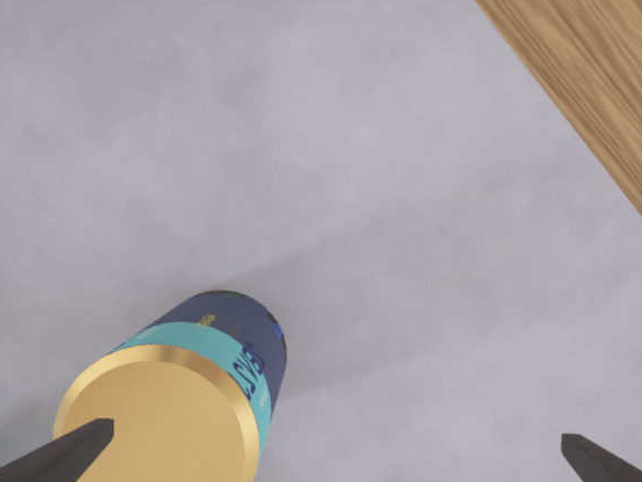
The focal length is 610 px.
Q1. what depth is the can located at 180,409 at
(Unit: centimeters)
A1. Around 19 cm.

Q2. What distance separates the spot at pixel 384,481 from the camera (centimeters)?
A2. Around 31.6 cm.

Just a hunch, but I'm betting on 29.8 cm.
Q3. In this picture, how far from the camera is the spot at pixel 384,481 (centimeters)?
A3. Around 31.6 cm.

